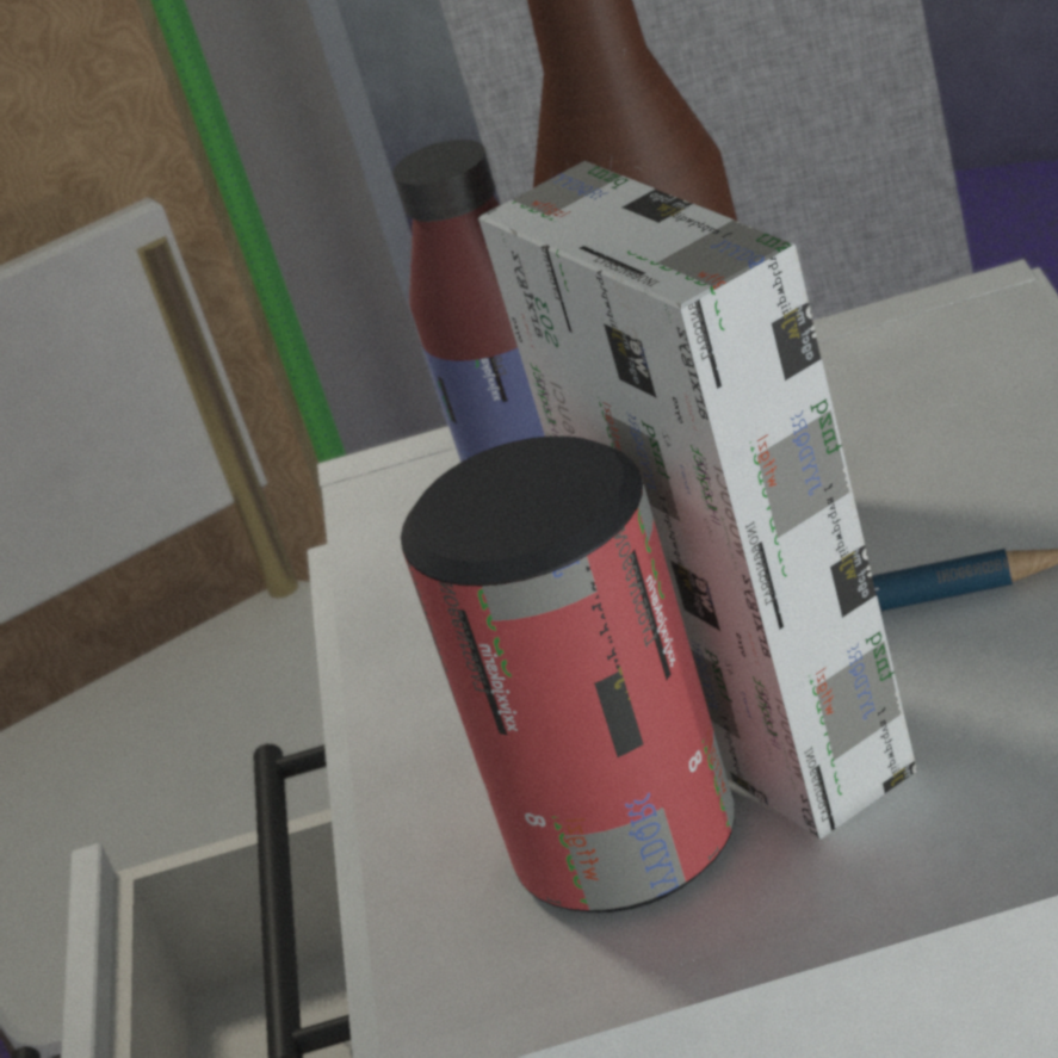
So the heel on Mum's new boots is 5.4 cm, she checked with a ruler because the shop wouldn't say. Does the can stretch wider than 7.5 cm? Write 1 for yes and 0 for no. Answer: 0
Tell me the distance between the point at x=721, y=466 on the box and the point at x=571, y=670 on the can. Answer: 6.7 cm
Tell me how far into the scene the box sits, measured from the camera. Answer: 65.9 cm
